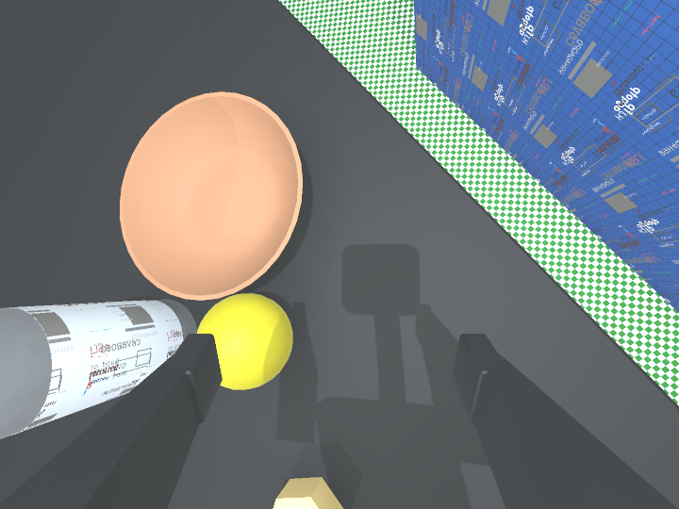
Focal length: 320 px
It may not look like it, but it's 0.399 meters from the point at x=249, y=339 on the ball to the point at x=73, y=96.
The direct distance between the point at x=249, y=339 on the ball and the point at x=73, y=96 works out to 0.399 meters.
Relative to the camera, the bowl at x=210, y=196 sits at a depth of 0.316 meters.
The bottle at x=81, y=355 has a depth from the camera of 0.206 meters.
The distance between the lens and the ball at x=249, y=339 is 0.222 meters.
